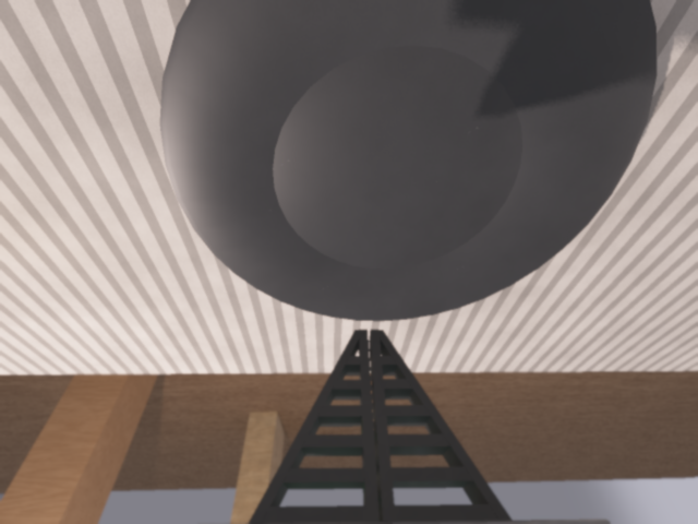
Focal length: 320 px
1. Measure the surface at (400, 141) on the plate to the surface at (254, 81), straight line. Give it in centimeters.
Roughly 7.5 centimetres.
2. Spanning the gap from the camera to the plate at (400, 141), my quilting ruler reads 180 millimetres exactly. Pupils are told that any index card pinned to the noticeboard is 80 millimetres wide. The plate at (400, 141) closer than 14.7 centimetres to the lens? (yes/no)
no
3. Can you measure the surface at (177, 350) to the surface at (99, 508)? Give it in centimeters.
It comes to 136.4 centimetres.
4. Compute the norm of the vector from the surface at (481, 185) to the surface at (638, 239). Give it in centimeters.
I get 14.6 centimetres.
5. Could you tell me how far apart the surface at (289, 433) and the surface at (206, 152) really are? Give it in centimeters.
I get 284.3 centimetres.
